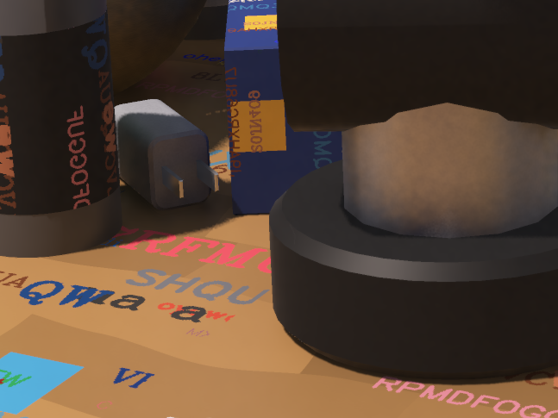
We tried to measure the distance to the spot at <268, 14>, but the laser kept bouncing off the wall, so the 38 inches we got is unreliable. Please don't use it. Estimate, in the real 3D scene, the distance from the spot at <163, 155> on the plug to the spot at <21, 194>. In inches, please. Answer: ~2.3 inches.
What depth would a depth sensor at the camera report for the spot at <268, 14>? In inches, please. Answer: ~28.7 inches.
